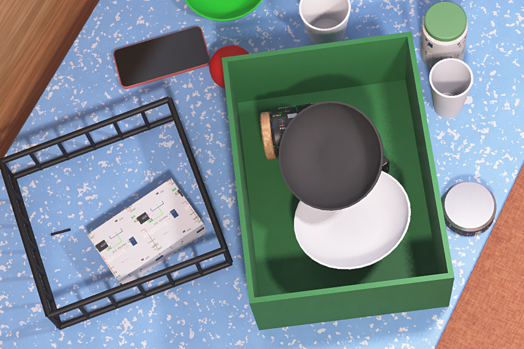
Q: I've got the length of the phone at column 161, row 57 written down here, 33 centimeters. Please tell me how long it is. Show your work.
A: Real size ≈ 33.0 cm, as given
There's nothing to calculate: the length is 33.0 cm.
